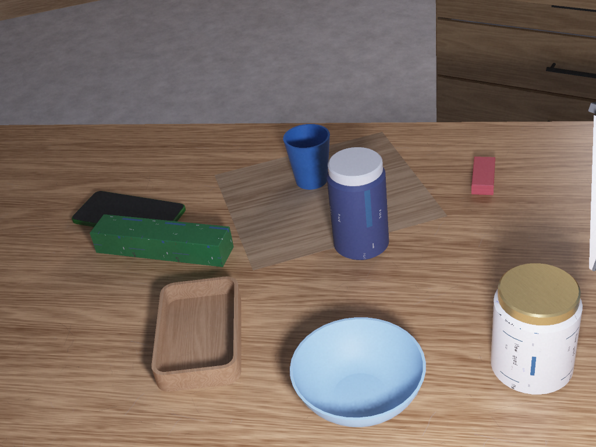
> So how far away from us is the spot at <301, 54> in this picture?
The spot at <301, 54> is at a depth of 3202 millimetres.
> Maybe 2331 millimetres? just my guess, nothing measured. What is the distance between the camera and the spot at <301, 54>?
The camera is separated from the spot at <301, 54> by 3202 millimetres.
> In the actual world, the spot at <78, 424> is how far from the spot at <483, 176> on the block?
The distance from the spot at <483, 176> on the block to the spot at <78, 424> is 632 millimetres.
